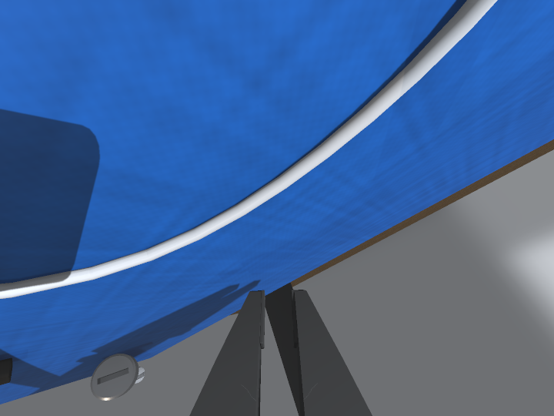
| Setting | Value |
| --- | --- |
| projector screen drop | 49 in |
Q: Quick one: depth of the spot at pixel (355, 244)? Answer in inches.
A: 6.3
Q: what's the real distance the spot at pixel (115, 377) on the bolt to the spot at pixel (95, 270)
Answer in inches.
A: 7.6
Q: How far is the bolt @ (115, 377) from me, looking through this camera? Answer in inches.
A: 7.6
